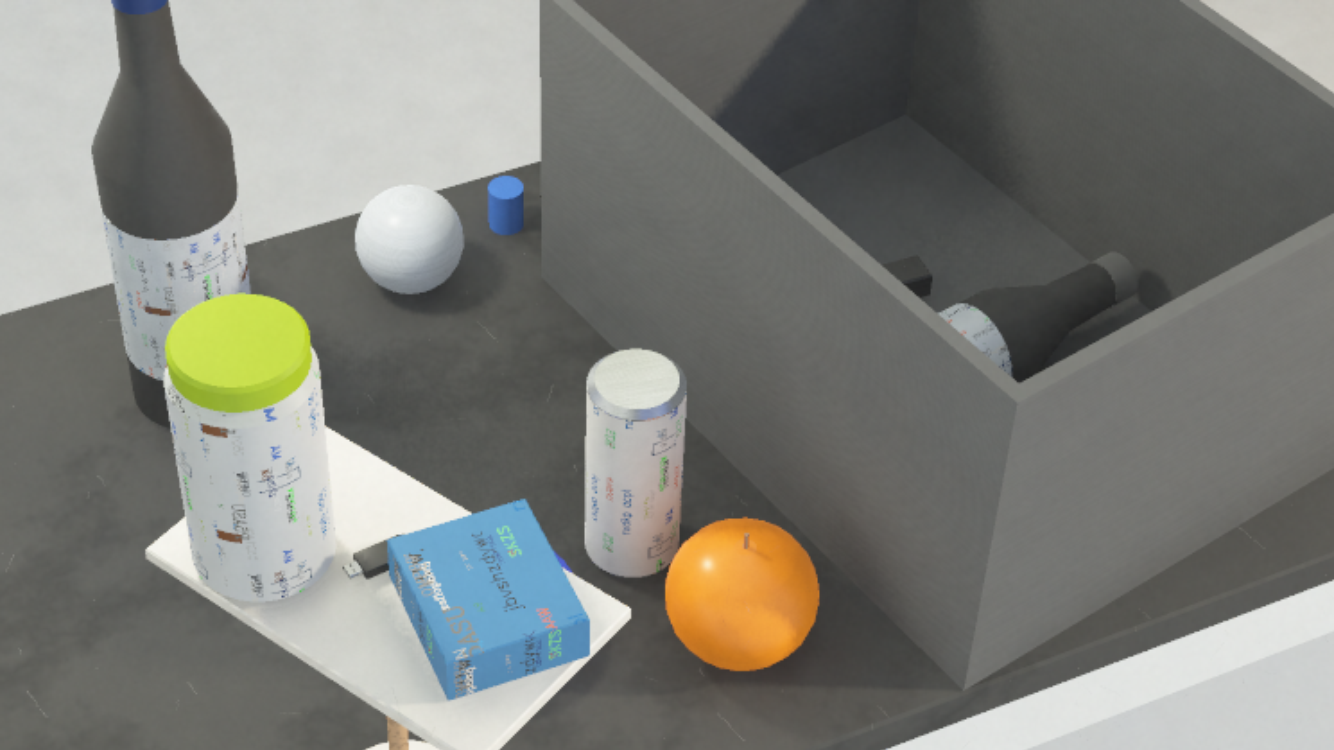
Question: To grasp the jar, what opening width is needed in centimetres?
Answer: 6.4

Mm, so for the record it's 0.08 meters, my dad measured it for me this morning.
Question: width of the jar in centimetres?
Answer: 8

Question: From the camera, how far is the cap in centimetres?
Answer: 196.9

